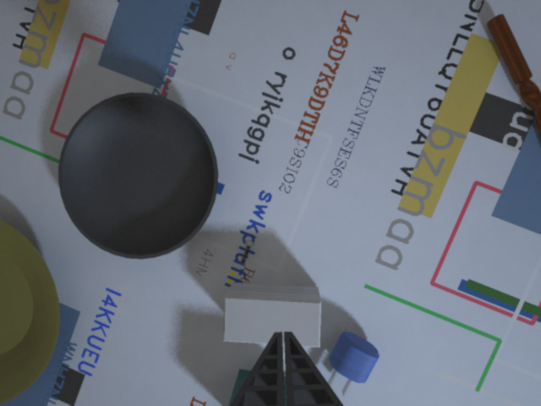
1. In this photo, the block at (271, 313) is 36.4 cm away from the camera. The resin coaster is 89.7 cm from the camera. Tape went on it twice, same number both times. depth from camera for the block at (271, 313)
36.4 cm.
